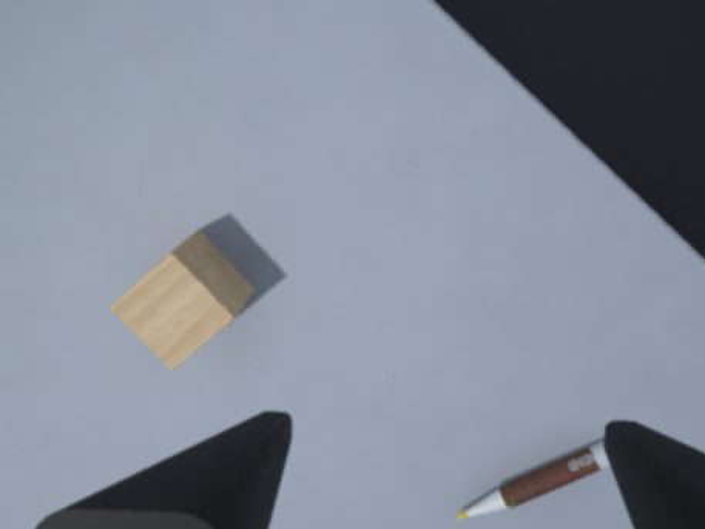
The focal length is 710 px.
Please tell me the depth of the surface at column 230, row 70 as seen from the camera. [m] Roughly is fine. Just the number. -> 0.4
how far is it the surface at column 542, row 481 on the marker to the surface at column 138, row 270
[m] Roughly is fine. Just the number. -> 0.29
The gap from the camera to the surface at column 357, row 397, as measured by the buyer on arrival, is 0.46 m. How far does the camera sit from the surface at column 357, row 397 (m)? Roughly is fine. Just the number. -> 0.46
